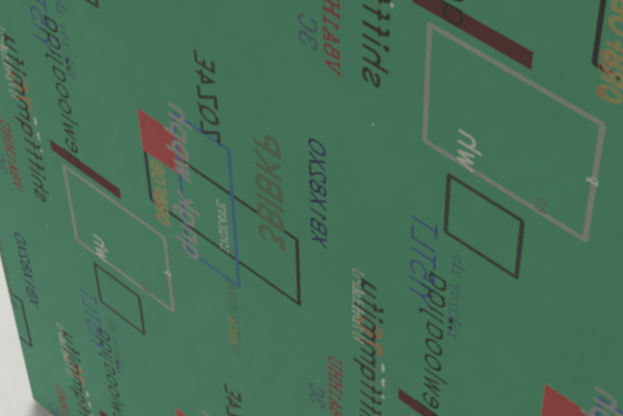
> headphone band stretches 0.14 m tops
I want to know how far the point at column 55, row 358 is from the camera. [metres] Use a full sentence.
The depth of the point at column 55, row 358 is 0.424 m.
